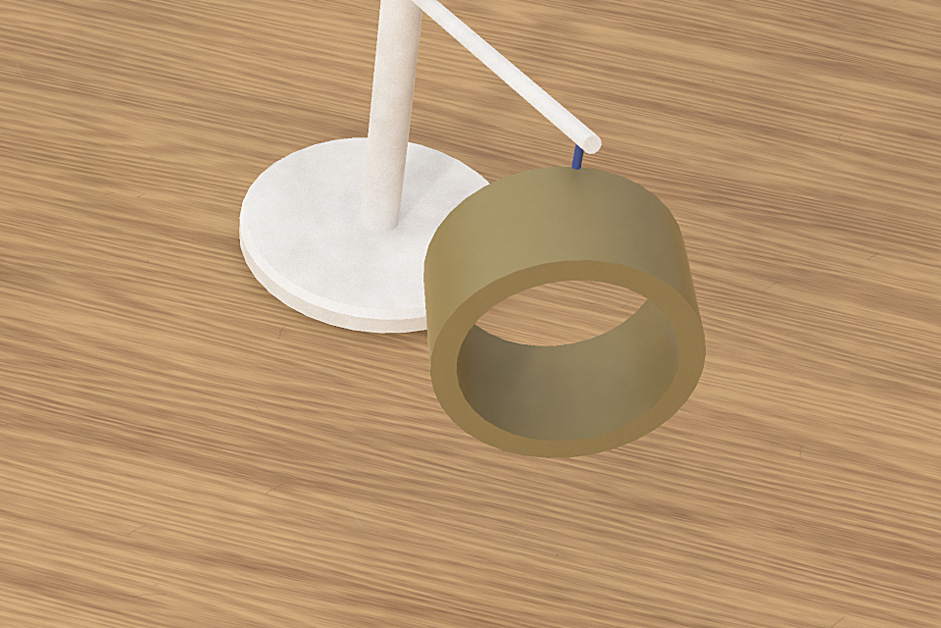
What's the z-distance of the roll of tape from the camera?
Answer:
0.727 m
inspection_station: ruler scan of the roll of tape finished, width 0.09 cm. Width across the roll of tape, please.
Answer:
0.09 cm can't be right. It looks like about 0.09 m.
